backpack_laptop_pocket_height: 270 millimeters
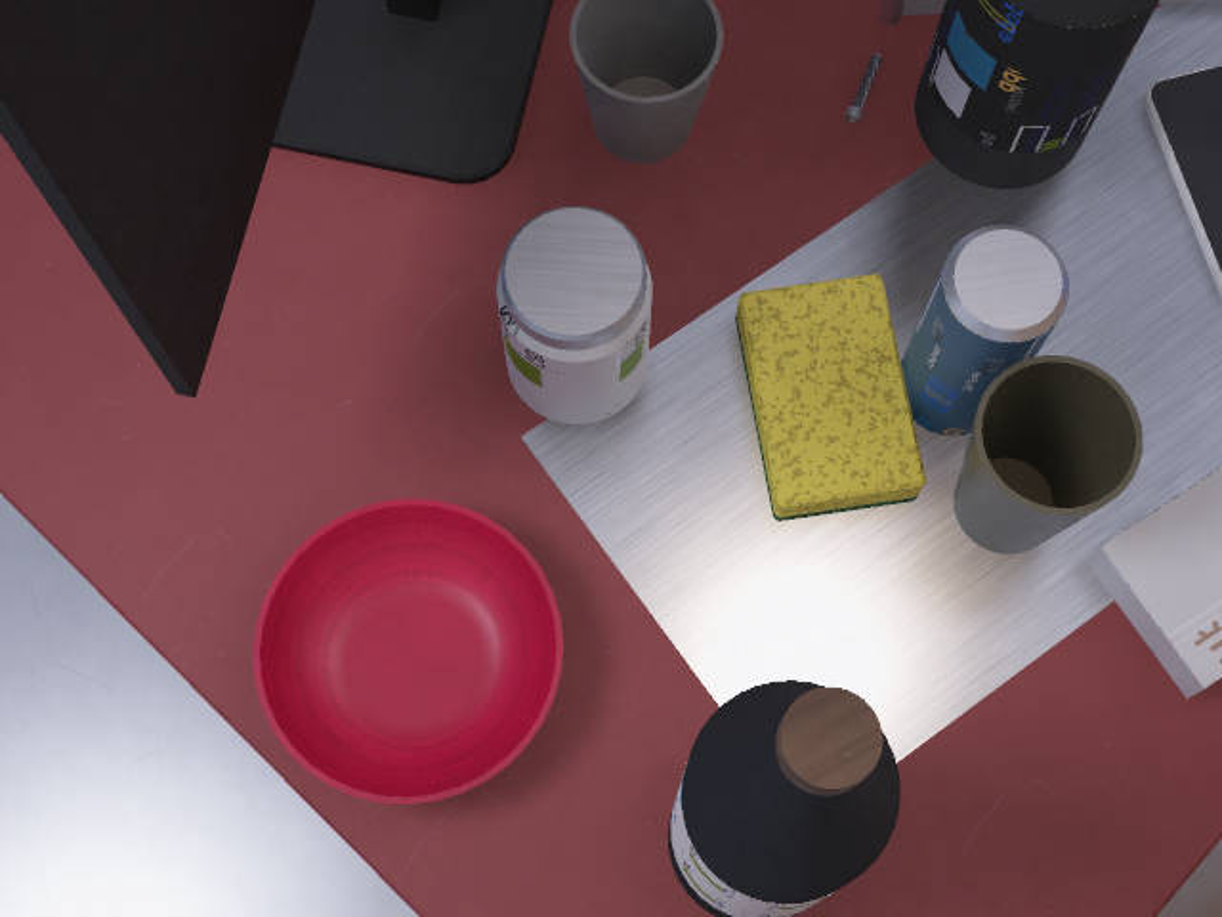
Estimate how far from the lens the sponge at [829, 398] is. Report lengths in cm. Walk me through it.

Actual span ≈ 11.1 cm
Opposite edges: (808, 282), (851, 509)
Span in the image = √((851 - 808)² + (509 - 282)²) = 231 px
Focal length ≈ 1820 px
Distance = focal length × actual span / span in the image = 1820 × 11.1 / 231 = 87.5 cm
